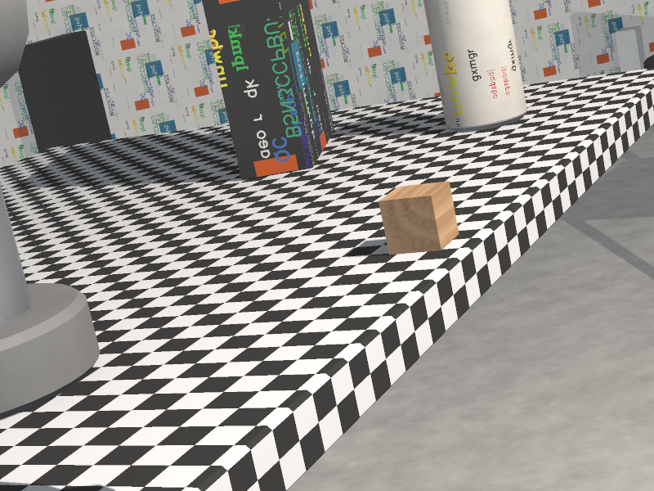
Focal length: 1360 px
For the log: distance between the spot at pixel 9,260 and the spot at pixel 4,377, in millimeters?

62 millimeters

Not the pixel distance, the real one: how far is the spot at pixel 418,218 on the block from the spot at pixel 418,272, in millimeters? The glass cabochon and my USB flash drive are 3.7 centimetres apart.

44 millimeters

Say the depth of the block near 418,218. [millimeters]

742 millimeters

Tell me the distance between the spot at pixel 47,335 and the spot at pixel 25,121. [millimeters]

3415 millimeters

